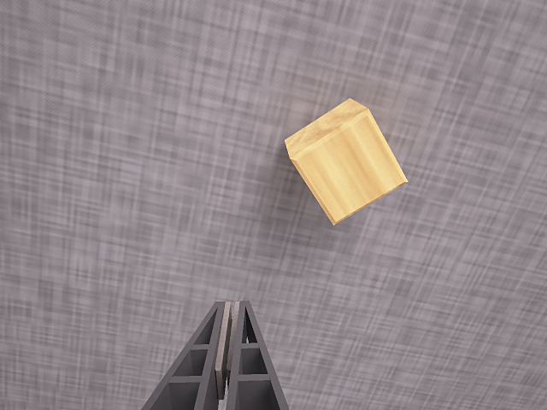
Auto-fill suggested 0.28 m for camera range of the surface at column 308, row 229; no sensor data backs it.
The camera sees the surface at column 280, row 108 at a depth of 0.16 m.
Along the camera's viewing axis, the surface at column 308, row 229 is 0.18 m out.
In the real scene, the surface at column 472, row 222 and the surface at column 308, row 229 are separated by 0.08 m, point to point.
